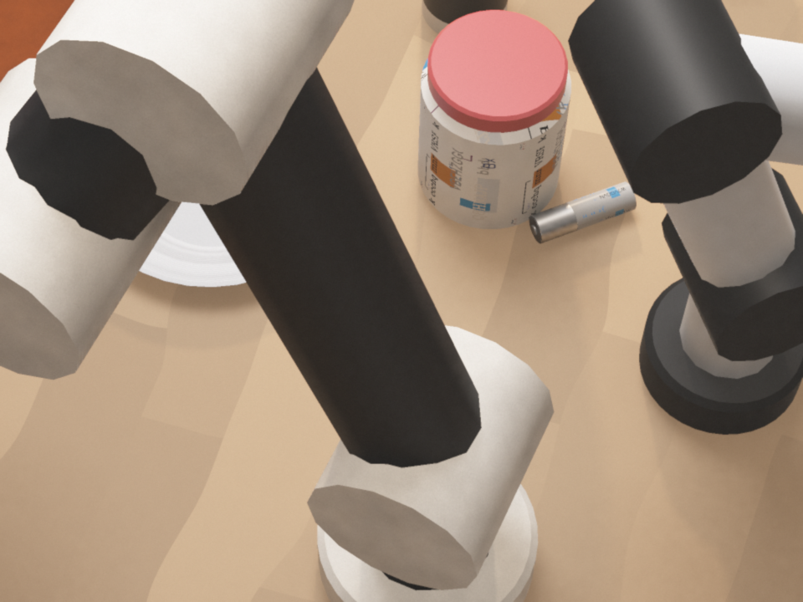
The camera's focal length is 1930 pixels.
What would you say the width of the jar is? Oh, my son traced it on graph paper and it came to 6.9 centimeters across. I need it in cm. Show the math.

Physical size: about 6.9 cm (from the question)
Answer: 6.9 cm
